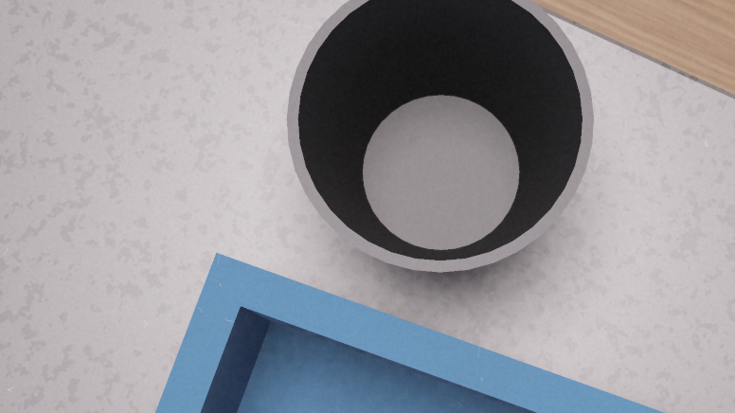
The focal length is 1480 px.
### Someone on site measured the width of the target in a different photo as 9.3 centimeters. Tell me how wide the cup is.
8 centimeters

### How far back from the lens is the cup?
48.1 centimeters

